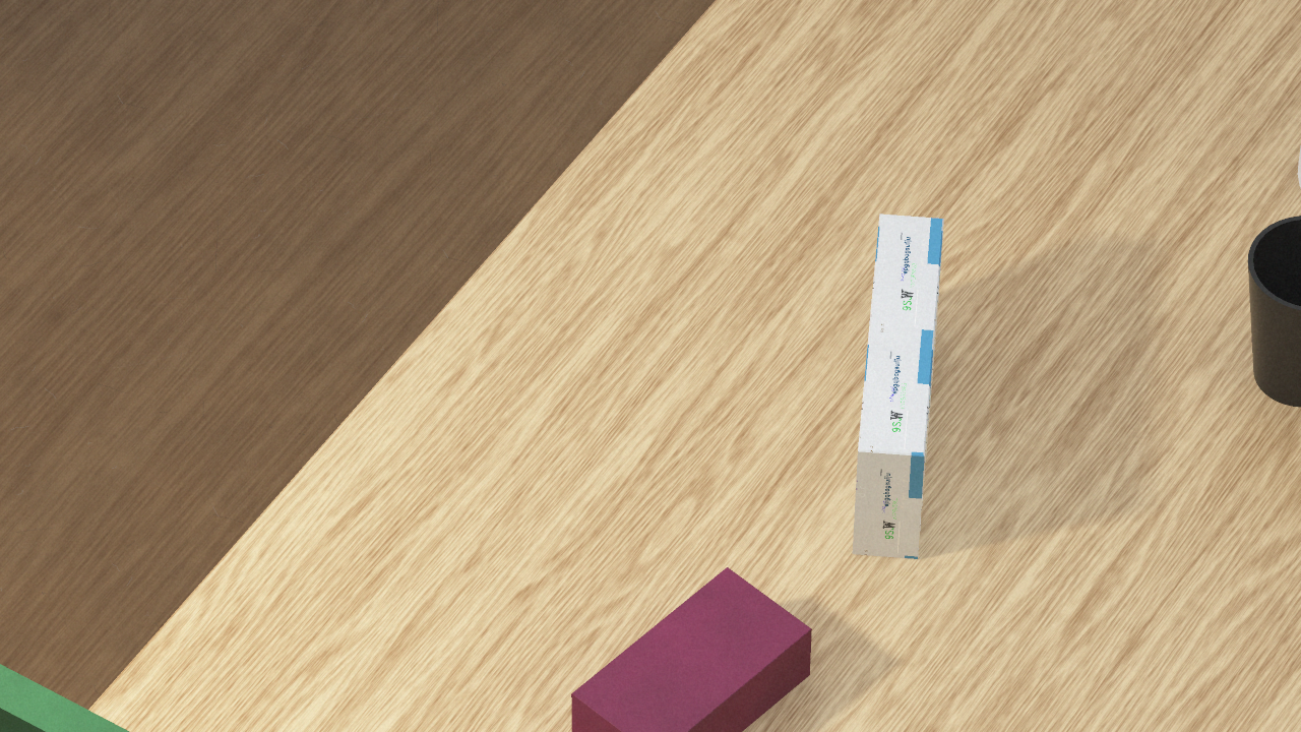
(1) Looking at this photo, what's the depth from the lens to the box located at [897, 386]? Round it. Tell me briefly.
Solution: Depth: 3.2 meters.
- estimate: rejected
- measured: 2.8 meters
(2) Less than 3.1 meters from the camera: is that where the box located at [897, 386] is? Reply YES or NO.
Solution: YES
